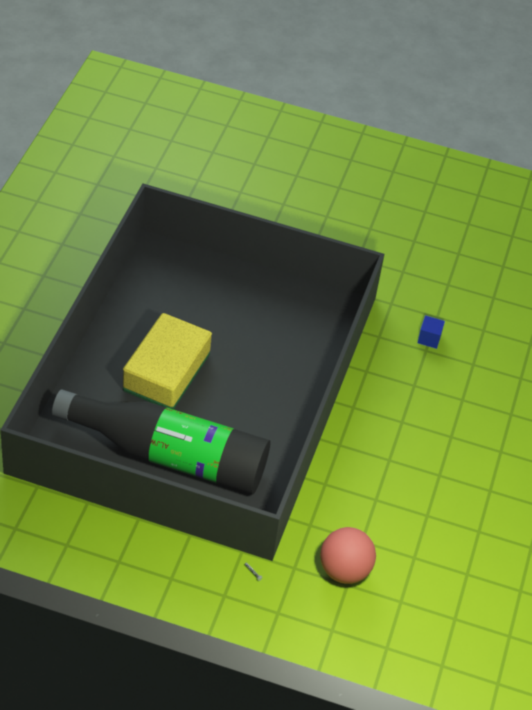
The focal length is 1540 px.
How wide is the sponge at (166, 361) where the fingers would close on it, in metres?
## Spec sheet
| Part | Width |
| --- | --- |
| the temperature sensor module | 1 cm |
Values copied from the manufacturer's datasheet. About 0.07 meters.
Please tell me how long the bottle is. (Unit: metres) About 0.23 meters.
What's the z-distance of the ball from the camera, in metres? About 1.53 meters.
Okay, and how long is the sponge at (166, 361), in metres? About 0.1 meters.
